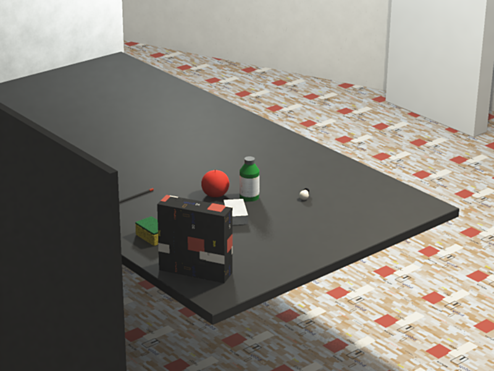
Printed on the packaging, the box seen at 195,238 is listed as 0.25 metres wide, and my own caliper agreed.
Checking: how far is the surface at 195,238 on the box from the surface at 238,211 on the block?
Straight line: 0.45 metres.
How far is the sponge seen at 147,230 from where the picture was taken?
Depth: 4.25 metres.
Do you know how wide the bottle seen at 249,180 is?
0.07 metres
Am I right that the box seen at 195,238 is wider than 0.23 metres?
yes
